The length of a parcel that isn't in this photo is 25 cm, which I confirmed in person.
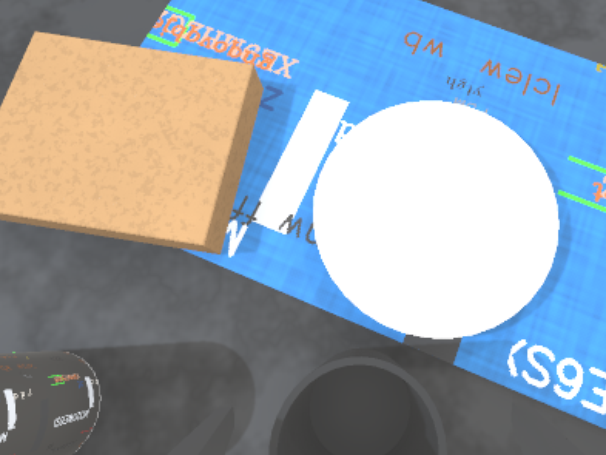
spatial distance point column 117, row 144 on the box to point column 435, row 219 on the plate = 21 cm
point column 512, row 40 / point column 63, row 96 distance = 33 cm
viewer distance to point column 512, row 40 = 31 cm
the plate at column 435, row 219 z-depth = 28 cm
